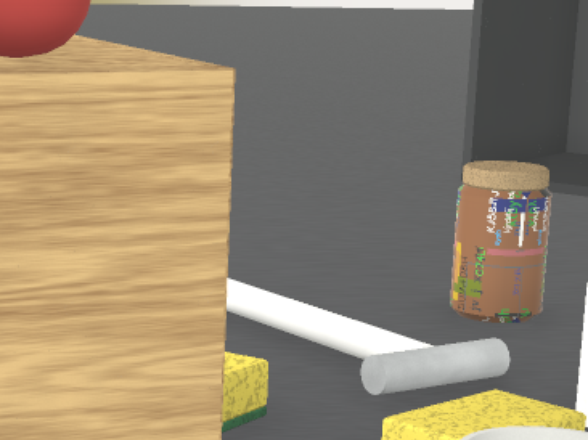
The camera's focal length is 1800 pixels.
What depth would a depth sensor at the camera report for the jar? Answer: about 1.4 metres
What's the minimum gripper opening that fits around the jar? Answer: about 0.07 metres
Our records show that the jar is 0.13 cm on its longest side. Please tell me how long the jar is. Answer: That 0.13 cm doesn't fit this picture. I'd estimate 0.13 metres.
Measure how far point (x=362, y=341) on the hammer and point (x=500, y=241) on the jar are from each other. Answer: about 0.19 metres
